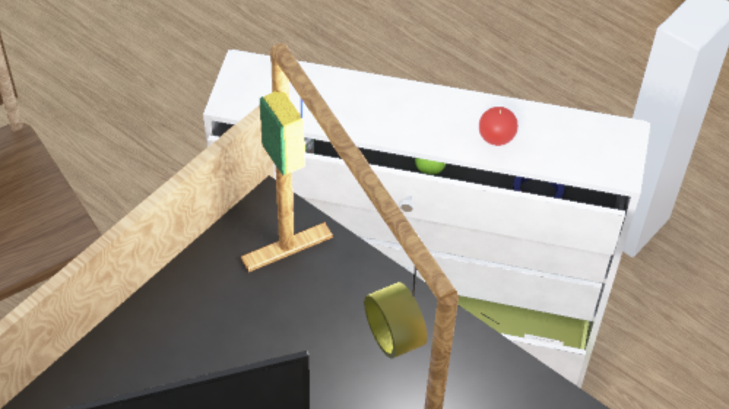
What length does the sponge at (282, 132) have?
roughly 0.12 meters
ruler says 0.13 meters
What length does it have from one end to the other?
0.13 meters
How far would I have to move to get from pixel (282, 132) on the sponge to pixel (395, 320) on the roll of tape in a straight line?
roughly 0.38 meters
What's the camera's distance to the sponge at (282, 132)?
roughly 2.12 meters
